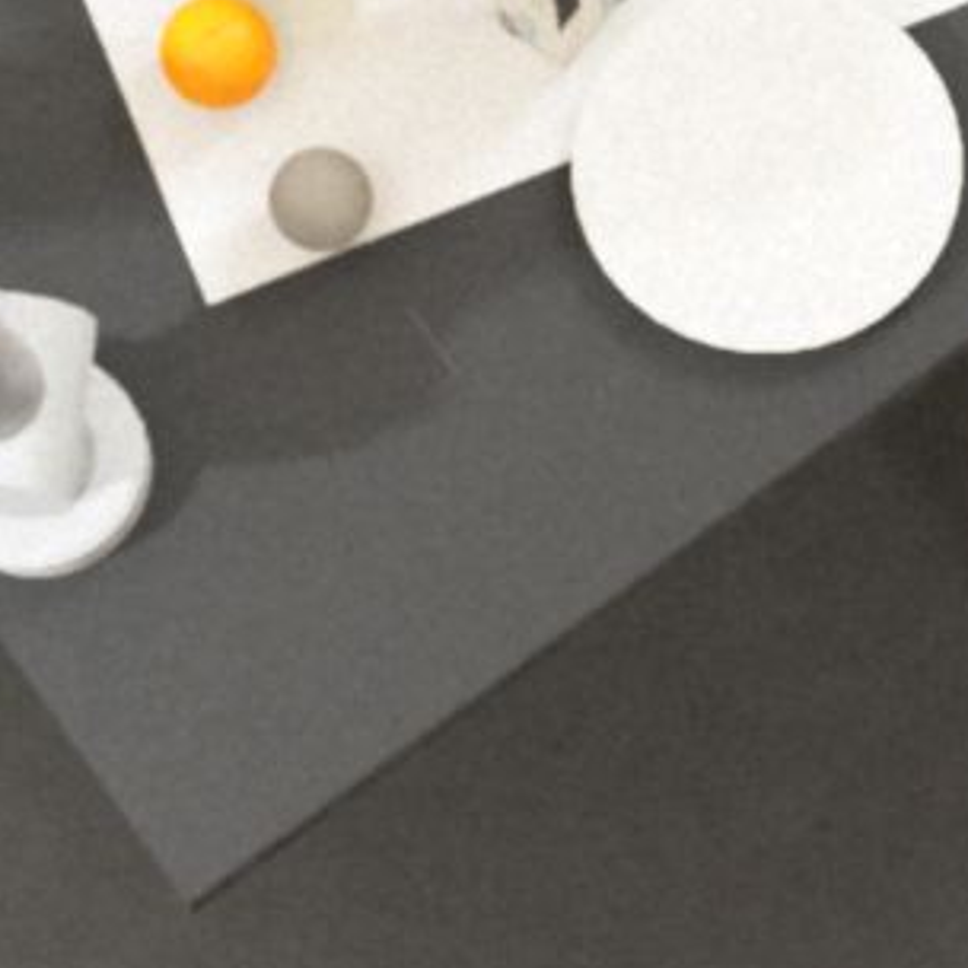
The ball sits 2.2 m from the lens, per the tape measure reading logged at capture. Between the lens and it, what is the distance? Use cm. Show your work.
Depth ≈ 220.0 cm (your figure)
No estimate is needed, so the answer is 220.0 cm.
